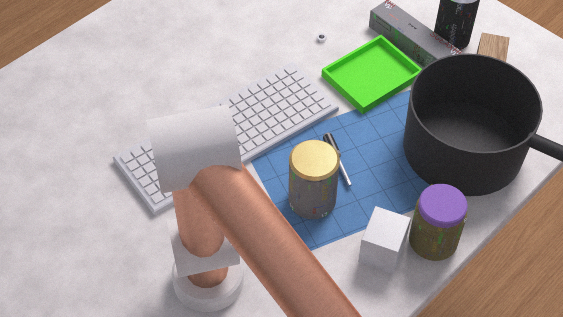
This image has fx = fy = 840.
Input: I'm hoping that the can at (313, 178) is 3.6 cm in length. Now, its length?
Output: Around 12.5 cm long.
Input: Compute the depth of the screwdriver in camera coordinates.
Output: The depth is 135.1 cm.
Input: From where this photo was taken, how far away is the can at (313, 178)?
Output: 119.4 cm from the camera.
